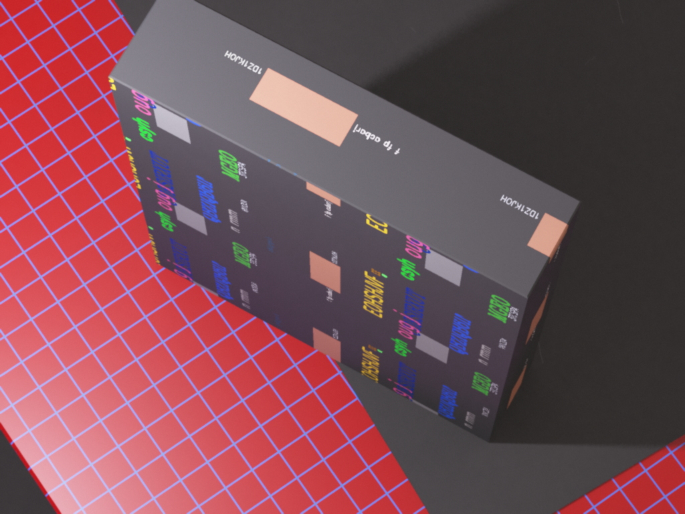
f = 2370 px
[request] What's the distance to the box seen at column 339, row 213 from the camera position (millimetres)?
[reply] about 1086 mm
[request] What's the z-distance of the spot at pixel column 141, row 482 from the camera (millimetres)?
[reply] about 1329 mm
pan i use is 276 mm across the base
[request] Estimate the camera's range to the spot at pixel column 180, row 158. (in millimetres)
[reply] about 1142 mm
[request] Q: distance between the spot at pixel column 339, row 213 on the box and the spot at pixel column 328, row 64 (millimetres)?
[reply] about 328 mm
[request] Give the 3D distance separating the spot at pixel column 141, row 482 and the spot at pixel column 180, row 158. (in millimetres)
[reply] about 258 mm
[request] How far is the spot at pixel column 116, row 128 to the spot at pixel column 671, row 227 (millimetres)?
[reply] about 328 mm
